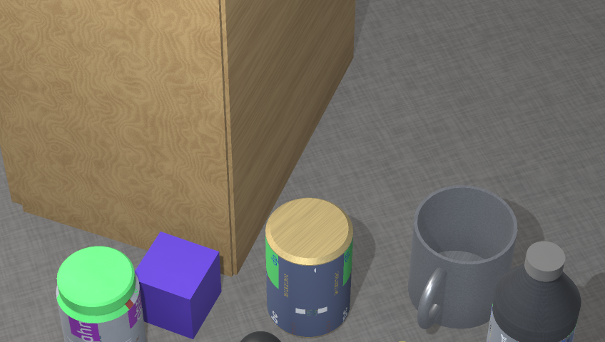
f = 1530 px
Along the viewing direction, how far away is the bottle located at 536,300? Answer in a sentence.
It's roughly 1194 mm from the lens.
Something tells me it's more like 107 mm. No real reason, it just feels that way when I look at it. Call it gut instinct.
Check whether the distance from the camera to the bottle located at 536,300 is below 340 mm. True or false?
false
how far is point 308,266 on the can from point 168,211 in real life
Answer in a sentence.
I'd say 158 mm.
